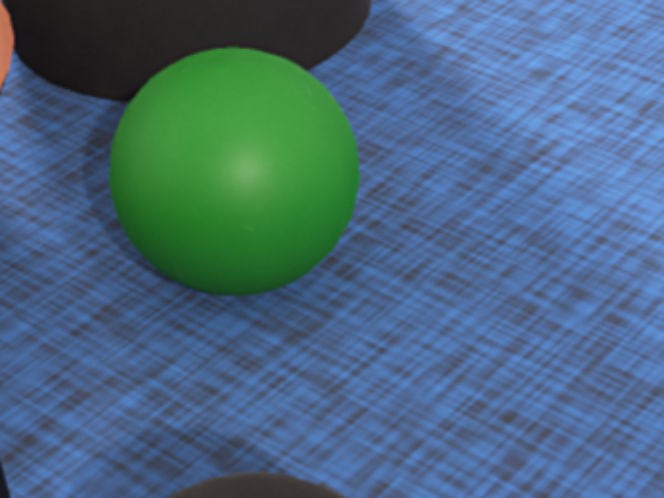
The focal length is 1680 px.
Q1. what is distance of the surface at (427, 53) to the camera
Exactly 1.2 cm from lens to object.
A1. I think there's been a mix-up: it looks like 33.8 cm, not 1.2 cm.

